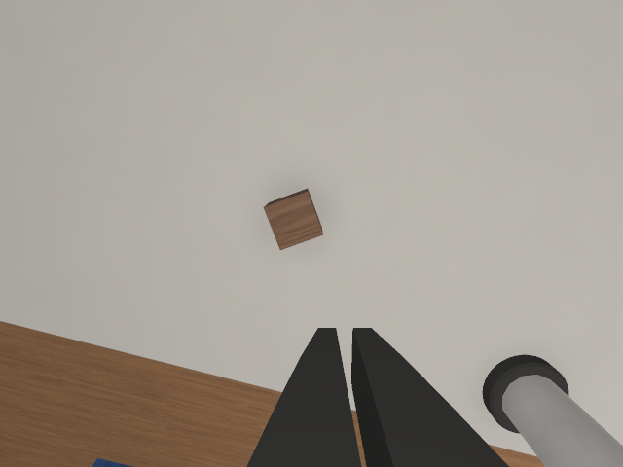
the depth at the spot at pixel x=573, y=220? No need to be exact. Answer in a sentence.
I'd say 40 cm.
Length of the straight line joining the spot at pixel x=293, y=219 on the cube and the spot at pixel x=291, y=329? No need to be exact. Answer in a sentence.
I get 14 cm.
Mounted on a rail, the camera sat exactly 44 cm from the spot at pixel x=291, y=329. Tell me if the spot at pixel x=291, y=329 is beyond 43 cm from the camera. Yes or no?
yes
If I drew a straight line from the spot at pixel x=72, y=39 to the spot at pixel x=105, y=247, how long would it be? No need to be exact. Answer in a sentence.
It comes to 22 cm.
